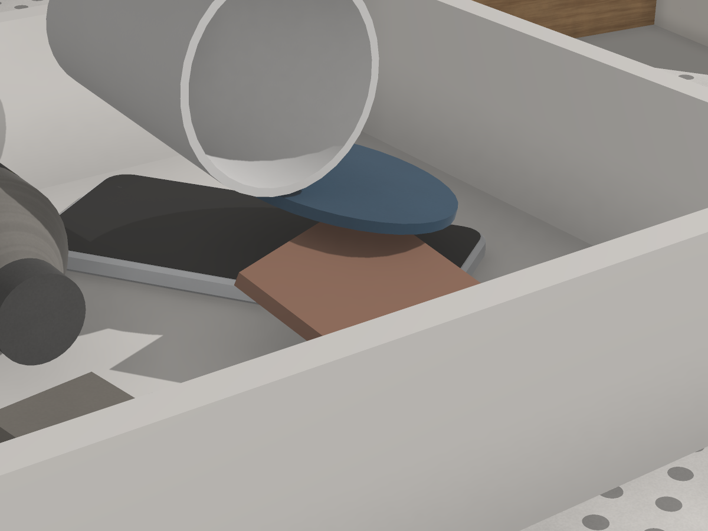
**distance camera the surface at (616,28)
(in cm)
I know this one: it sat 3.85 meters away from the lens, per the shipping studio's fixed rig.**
385 cm.

